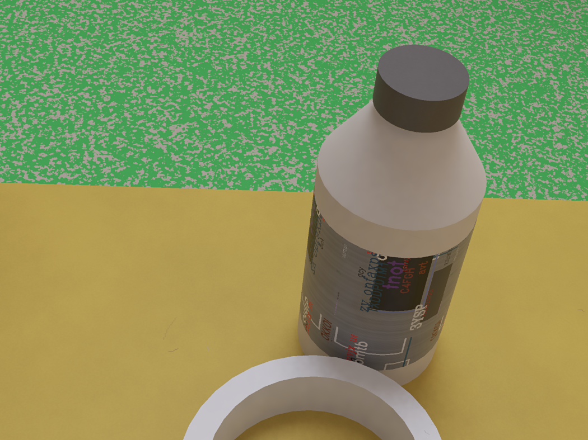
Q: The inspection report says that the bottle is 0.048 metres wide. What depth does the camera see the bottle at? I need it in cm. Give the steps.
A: Physical span = 4.8 cm (your figure)
Edge pixels: (315, 184), (472, 234)
Span in the image = sqrt((472 - 315)^2 + (234 - 184)^2) = 165 px
Focal length: about 870 px
Distance = focal length * physical span / span in the image = 870 * 4.8 / 165 = 25.3 cm
